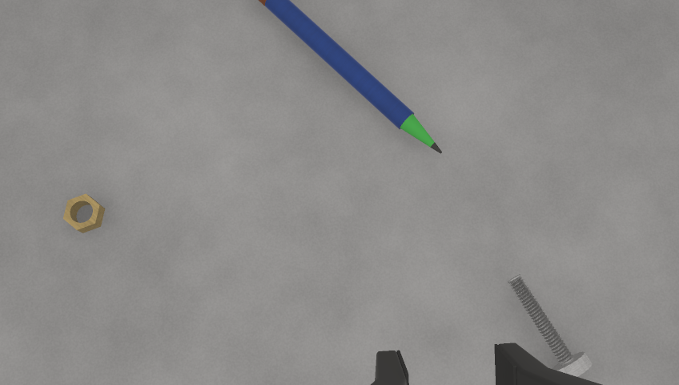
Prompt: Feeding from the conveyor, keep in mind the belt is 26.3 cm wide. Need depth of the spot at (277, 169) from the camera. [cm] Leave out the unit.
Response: 26.7

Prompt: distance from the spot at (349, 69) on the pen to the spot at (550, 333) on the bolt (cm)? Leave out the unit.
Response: 13.1

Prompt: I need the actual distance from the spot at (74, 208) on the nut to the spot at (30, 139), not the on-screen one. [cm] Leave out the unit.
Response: 3.8

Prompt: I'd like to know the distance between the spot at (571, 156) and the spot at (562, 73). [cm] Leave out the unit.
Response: 3.7

